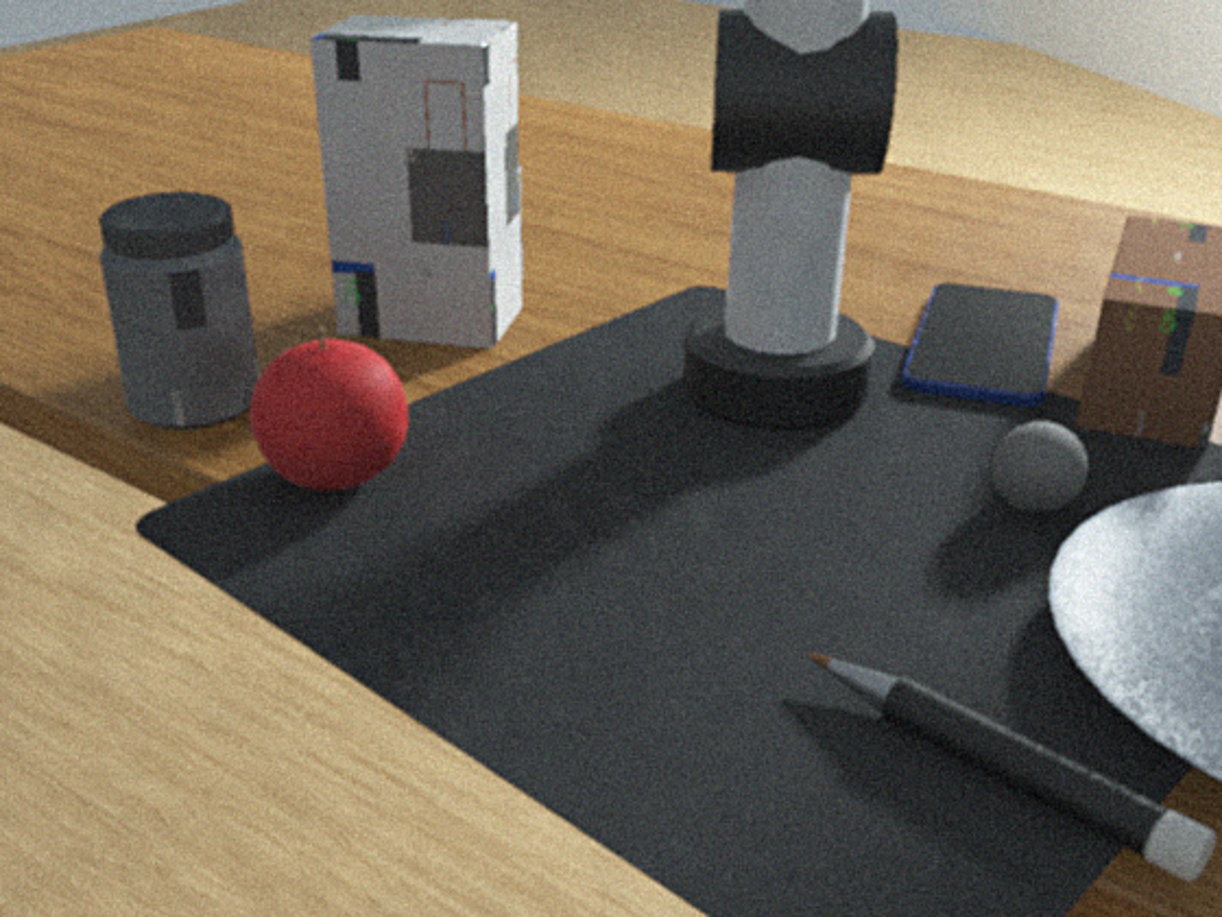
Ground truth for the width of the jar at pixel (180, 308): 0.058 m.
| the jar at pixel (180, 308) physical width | 0.058 m |
